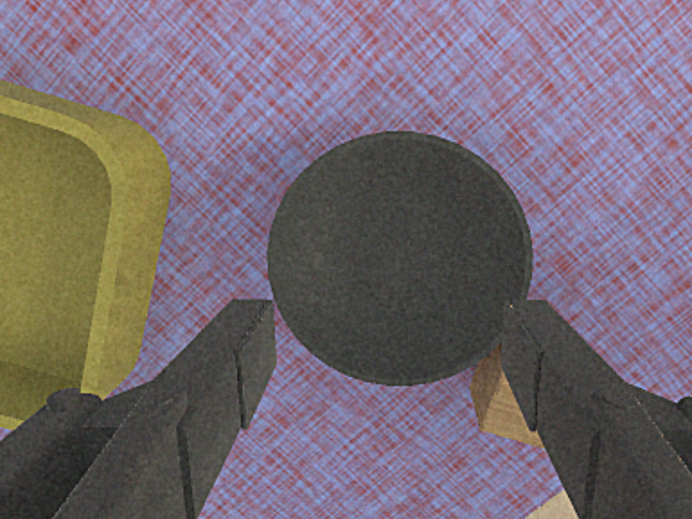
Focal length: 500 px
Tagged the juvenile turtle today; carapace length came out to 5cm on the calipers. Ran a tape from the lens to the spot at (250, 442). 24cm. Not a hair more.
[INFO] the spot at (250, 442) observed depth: 24cm
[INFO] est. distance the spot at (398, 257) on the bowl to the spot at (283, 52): 9cm
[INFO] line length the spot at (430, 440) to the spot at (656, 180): 15cm
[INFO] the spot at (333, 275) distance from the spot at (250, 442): 9cm
